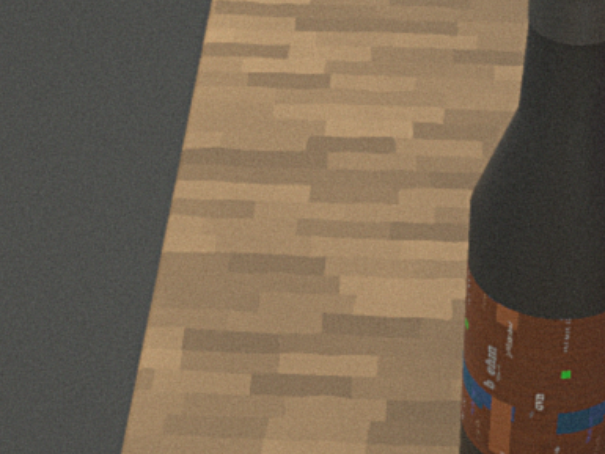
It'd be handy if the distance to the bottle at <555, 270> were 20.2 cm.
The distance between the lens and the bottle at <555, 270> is 61.3 cm.
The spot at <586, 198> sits 60.4 cm from the camera.
